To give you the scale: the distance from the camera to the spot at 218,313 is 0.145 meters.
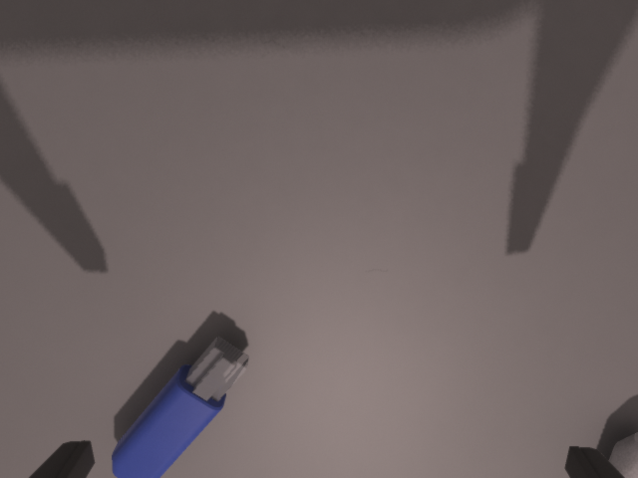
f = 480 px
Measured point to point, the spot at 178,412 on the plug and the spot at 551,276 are 0.118 meters apart.
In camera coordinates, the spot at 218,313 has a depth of 0.145 meters.
